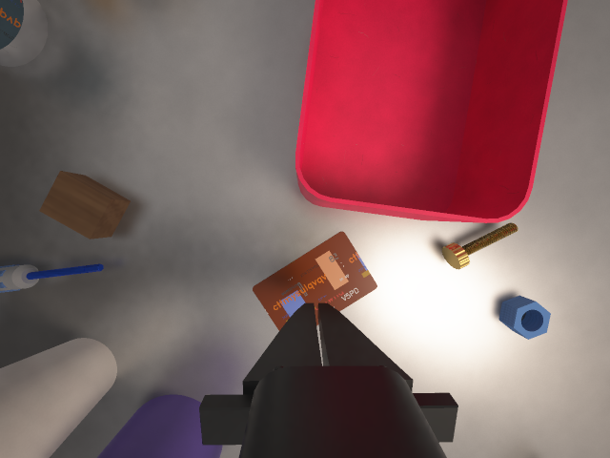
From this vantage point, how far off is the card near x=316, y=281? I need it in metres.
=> 0.184
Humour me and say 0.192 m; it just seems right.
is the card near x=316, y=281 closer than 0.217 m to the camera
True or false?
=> True.
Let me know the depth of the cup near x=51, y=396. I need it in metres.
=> 0.137
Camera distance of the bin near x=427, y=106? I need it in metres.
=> 0.175
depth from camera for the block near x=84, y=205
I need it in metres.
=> 0.162
